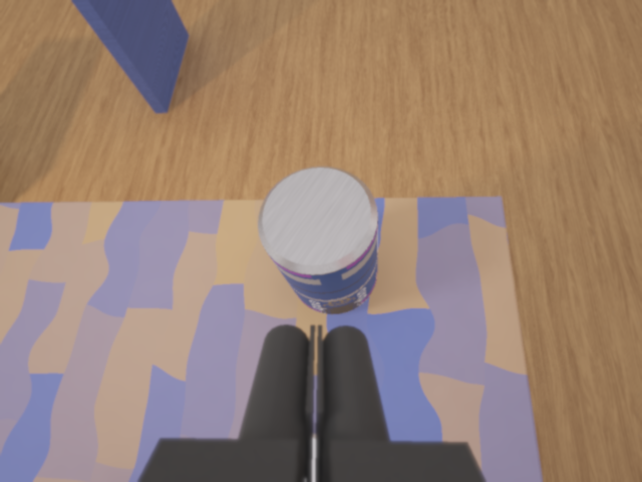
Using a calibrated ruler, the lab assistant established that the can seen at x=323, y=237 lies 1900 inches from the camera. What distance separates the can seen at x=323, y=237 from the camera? 1900 inches can't be right. It looks like about 8.7 inches.
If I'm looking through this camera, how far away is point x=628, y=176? 43.1 inches
